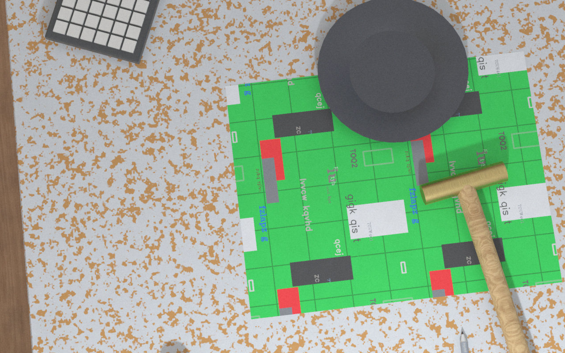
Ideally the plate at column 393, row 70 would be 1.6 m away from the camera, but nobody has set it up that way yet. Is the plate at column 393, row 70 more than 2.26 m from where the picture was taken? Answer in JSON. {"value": false}
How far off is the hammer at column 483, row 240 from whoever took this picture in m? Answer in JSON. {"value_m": 1.37}
